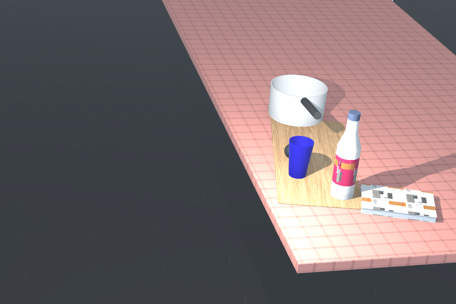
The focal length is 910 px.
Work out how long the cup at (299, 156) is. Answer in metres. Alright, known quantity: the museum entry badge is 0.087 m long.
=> about 0.11 m
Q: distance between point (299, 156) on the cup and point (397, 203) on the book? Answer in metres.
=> about 0.28 m
